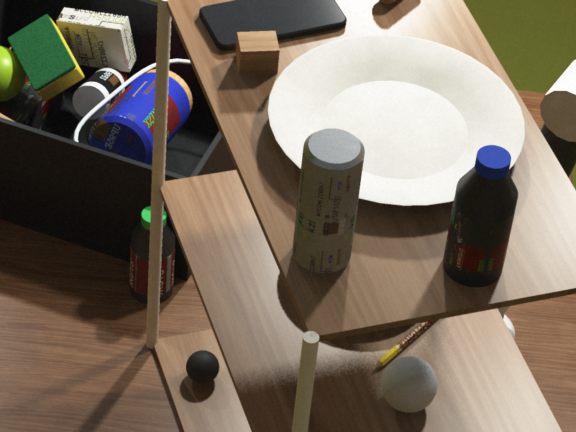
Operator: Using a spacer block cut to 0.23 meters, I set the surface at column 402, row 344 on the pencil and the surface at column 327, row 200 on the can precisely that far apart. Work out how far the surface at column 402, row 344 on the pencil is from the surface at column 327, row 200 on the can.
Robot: 0.23 meters
